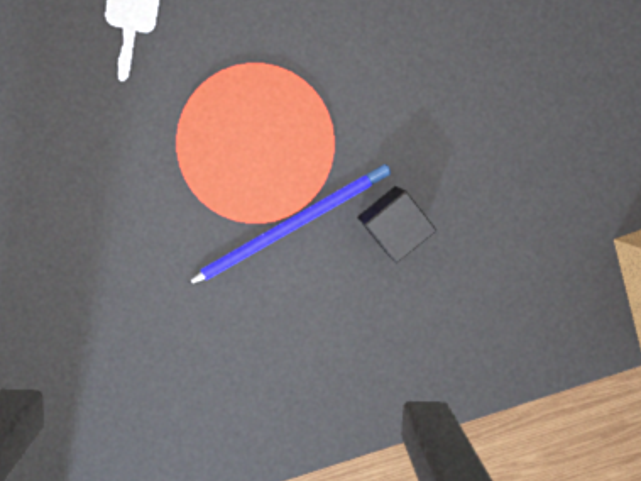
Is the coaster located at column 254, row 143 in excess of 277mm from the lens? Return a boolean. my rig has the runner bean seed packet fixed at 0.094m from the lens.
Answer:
true
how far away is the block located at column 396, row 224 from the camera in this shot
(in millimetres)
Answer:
roughly 365mm
